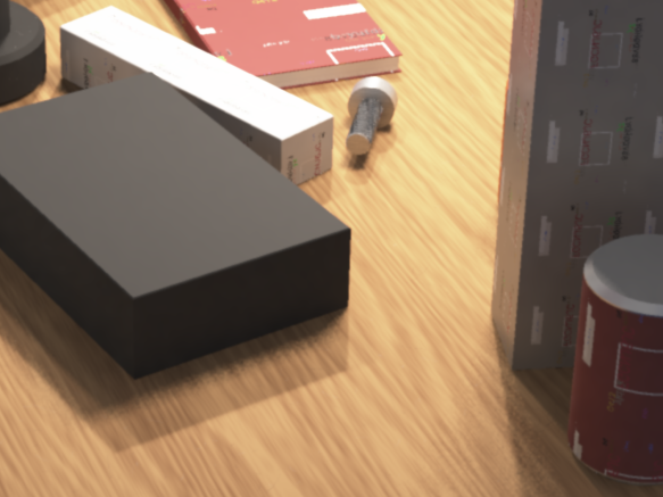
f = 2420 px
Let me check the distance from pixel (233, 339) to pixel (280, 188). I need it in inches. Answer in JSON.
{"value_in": 3.9}
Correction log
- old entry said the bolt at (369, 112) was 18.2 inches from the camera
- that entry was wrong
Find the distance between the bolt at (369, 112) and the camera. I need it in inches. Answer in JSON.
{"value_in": 59.7}
